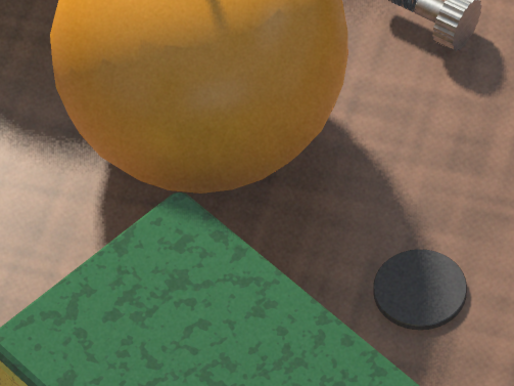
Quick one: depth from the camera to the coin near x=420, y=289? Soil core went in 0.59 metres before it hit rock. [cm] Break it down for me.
True size ≈ 2.2 cm
Opposite edges: (373, 289), (466, 289)
Apparent size = 466 - 373 = 93 px
Focal length ≈ 2850 px
Distance from the camera = focal length · true size / apparent size = 2850 · 2.2 / 93 = 67.4 cm
